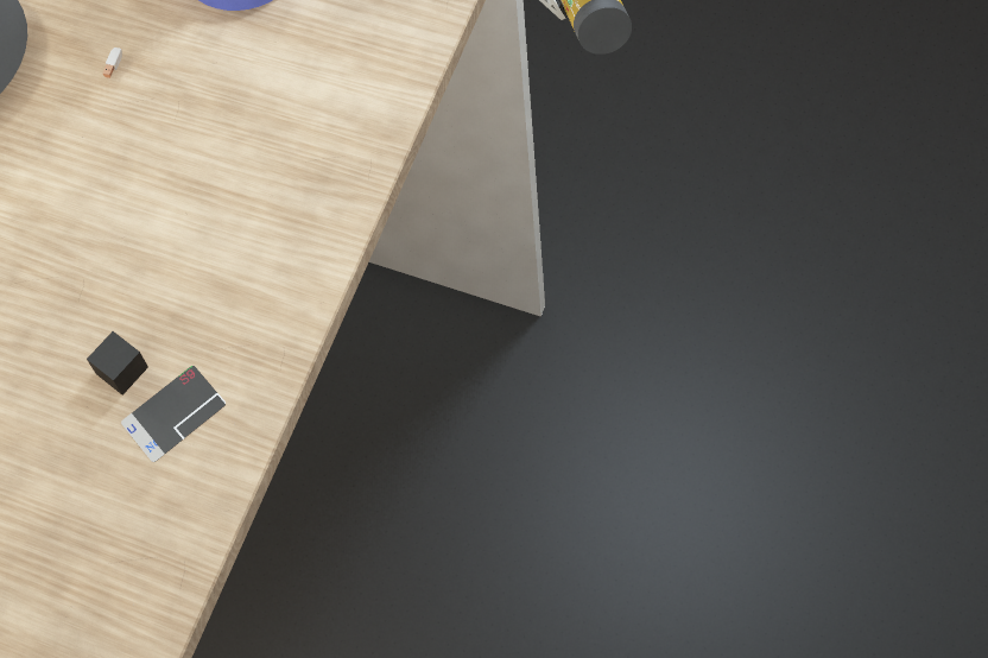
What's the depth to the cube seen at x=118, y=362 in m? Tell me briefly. It's 1.59 m away.
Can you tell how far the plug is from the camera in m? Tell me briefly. 1.8 m, roughly.
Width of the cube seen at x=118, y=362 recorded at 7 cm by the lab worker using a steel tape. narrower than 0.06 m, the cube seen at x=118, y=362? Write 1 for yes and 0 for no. 0
